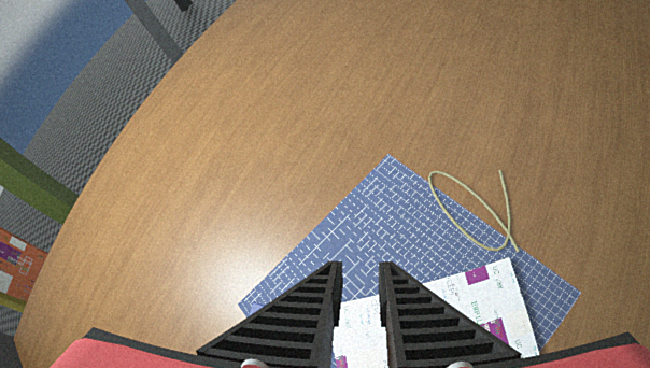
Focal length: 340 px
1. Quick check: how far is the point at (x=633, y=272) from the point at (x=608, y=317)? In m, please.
0.063
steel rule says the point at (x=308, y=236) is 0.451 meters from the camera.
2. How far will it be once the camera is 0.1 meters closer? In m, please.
0.351
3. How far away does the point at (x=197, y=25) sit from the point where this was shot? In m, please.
2.437
